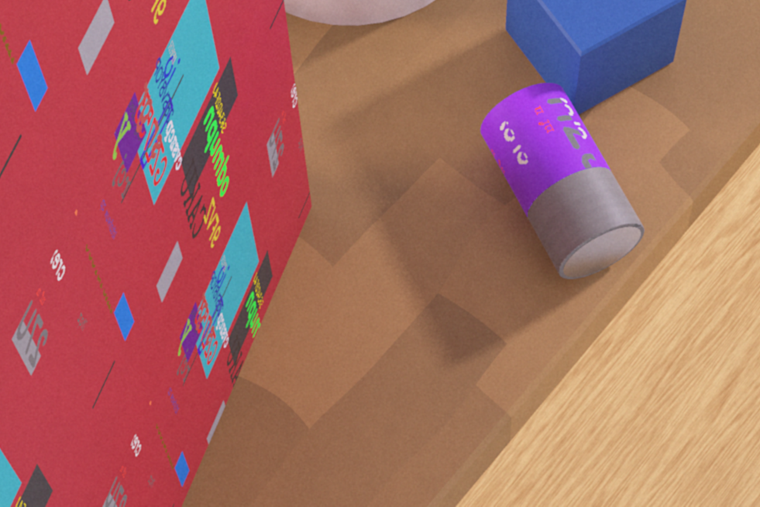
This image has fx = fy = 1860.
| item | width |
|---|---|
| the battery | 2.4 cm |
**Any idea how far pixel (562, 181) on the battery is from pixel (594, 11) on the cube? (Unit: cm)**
4.7 cm

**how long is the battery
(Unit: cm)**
5.1 cm

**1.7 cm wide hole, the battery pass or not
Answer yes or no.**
No

